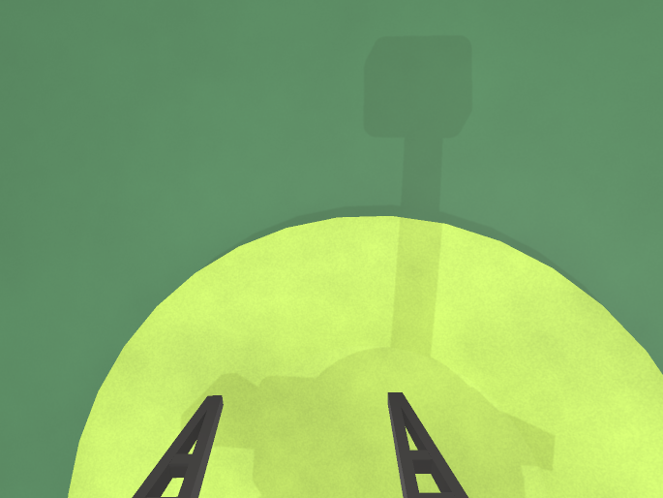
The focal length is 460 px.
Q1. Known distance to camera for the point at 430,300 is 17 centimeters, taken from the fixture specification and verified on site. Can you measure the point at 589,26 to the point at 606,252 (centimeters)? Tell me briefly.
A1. Straight line: 9 centimeters.

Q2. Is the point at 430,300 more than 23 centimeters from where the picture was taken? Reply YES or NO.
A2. NO

